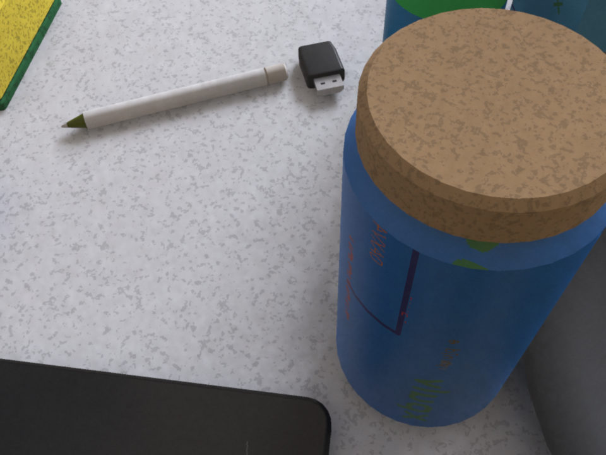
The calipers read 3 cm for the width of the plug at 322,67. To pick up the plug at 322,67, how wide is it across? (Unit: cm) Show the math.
Physical size = 3.0 cm (from the question)
So the width is 3.0 cm.
